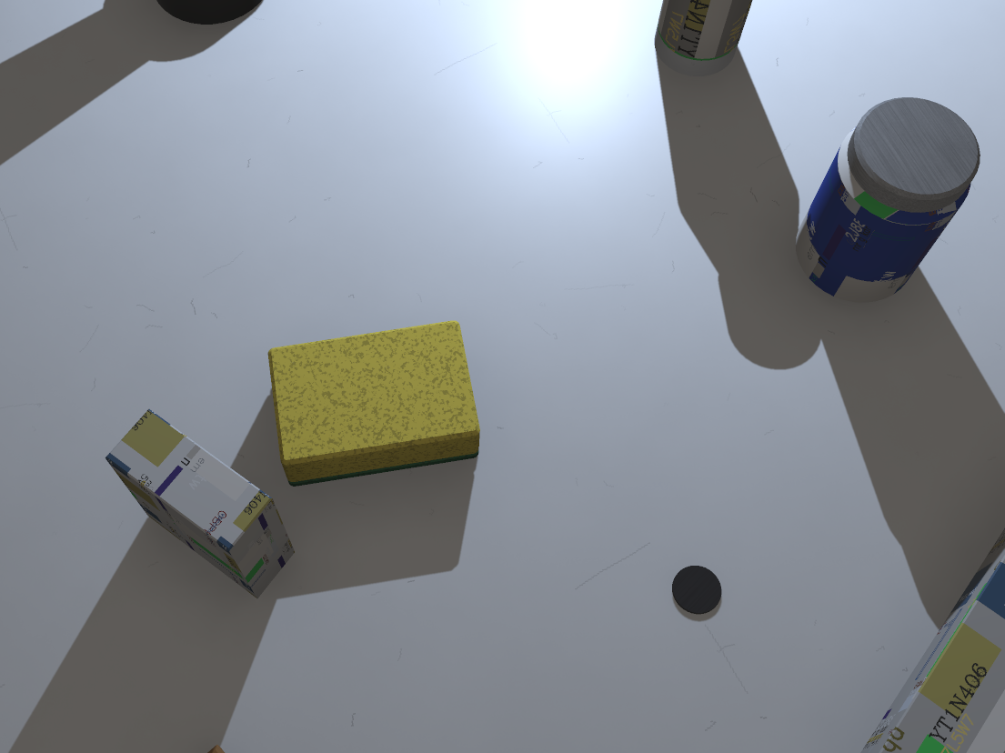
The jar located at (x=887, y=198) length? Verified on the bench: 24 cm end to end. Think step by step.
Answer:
Actual size = 24.0 cm (as stated)
No estimate is needed, so the answer is 24.0 cm.
